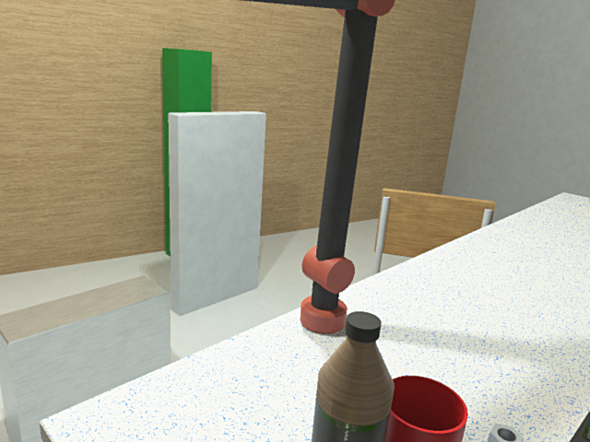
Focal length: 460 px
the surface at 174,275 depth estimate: 2.378 m
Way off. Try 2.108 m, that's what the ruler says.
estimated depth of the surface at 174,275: 2.108 m
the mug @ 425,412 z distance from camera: 0.478 m
